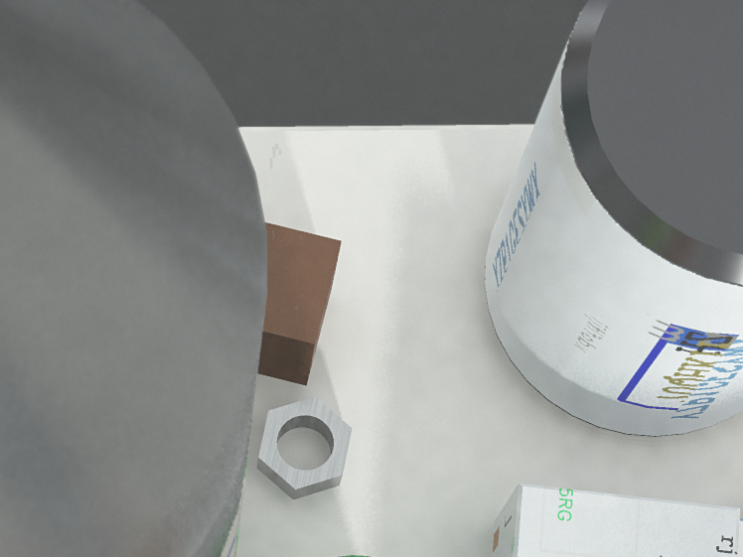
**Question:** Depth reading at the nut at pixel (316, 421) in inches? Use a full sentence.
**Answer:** The distance from the camera to the nut at pixel (316, 421) is 18.7in.

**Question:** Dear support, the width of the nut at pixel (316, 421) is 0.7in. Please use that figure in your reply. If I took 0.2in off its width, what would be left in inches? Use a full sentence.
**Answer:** Going by the figure you gave, it's 0.5in.

